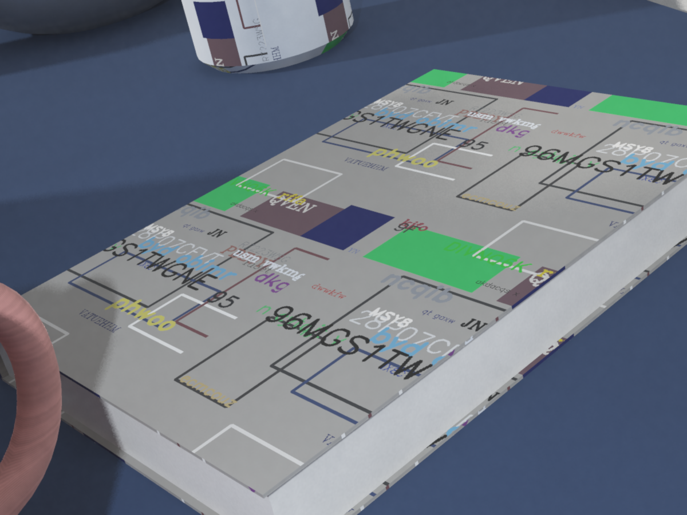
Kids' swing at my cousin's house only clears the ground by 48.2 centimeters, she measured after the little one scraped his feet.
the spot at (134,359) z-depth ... 28 centimeters
